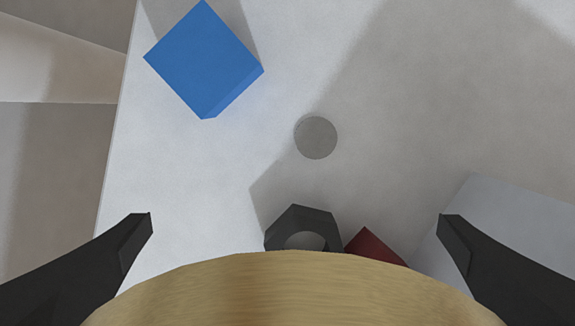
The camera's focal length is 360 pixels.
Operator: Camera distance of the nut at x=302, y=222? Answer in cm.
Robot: 18cm
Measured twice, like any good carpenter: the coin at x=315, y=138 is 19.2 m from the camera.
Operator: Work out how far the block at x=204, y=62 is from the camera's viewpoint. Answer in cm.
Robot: 15.3cm
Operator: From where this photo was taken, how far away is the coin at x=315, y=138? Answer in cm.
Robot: I think there's been a mix-up: it looks like 19.2cm, not 19.2 m.
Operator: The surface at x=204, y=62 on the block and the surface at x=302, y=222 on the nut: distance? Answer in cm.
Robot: 8.8cm
